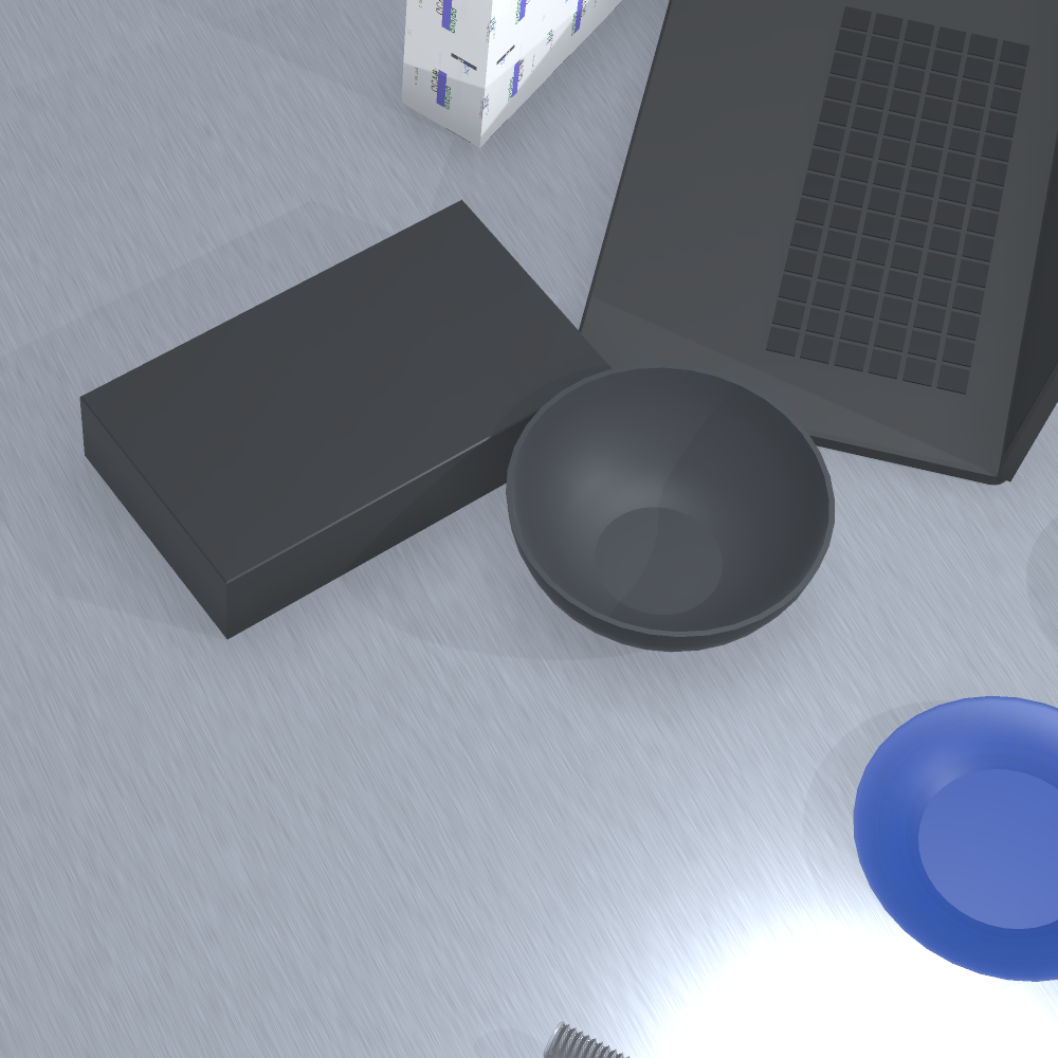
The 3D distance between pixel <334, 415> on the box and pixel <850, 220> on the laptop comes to 34 cm.
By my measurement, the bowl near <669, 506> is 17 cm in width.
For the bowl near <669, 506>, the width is 17 cm.
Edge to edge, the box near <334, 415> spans 15 cm.
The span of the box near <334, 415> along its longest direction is 25 cm.
